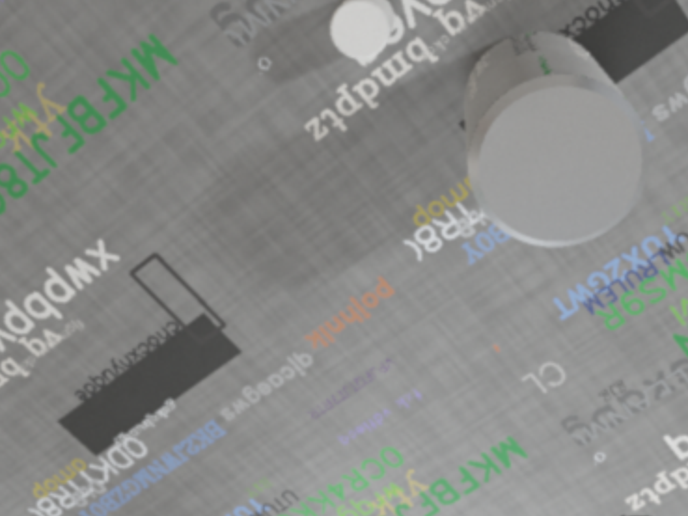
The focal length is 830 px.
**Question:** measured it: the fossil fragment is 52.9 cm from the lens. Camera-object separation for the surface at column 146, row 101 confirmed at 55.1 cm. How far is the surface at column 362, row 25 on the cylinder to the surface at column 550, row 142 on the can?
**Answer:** Straight line: 14.1 cm.

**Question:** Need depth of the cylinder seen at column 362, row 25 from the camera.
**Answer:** That's 46.8 cm.

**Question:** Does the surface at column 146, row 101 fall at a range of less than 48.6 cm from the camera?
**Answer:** No

